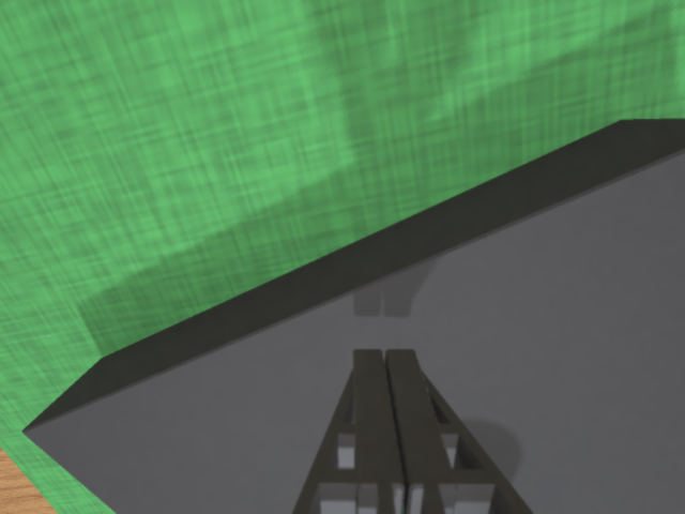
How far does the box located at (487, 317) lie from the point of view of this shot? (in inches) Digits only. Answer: 3.9
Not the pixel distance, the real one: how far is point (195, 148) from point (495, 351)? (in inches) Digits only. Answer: 5.2
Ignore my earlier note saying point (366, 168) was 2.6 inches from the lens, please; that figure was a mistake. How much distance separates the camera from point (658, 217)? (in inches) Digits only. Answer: 3.4
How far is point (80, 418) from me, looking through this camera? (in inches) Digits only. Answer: 4.9
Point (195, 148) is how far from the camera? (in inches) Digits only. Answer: 5
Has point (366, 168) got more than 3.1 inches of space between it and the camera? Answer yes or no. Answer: yes
